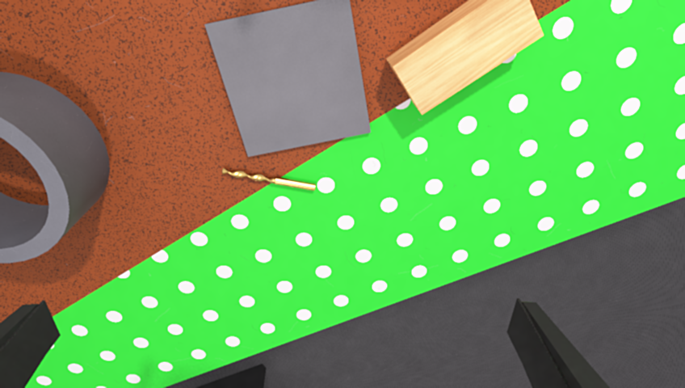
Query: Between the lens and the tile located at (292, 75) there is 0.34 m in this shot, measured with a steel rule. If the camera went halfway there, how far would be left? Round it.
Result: It works out to 0.17 m.
